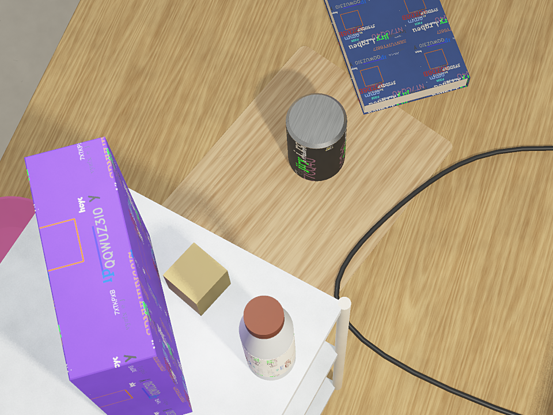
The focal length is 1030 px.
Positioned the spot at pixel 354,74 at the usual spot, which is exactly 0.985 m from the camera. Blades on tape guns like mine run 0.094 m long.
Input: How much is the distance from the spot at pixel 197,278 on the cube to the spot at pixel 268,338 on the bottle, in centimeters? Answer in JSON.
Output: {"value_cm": 9.3}
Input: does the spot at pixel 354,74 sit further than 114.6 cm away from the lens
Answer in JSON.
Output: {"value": false}
